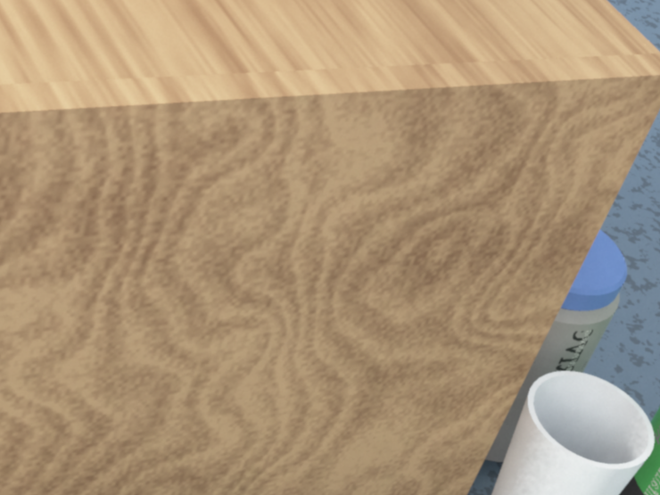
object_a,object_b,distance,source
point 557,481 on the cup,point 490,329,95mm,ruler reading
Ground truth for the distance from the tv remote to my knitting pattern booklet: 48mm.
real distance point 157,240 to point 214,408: 111mm
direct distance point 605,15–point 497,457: 295mm
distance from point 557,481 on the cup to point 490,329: 95mm
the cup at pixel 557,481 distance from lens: 733mm
